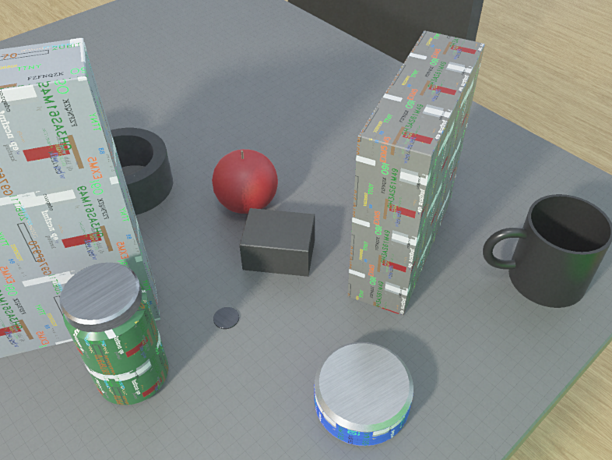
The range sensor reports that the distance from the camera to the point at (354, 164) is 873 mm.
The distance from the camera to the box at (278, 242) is 711 mm.
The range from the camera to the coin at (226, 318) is 693 mm.
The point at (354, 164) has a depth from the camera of 873 mm.
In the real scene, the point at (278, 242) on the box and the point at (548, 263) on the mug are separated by 298 mm, point to point.
